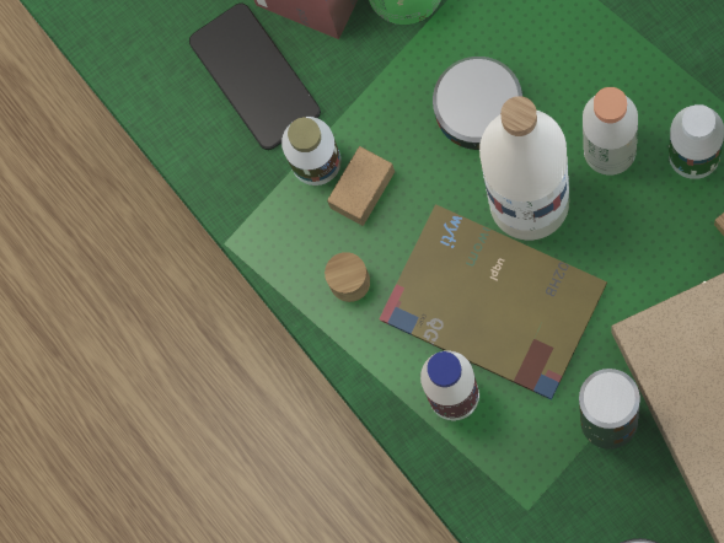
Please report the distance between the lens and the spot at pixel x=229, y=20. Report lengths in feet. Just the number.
7.9
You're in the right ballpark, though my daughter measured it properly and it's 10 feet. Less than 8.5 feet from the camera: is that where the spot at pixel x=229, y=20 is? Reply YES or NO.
NO
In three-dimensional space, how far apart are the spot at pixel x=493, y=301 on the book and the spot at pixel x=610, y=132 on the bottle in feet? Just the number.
0.9
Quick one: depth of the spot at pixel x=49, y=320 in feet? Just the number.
12.8
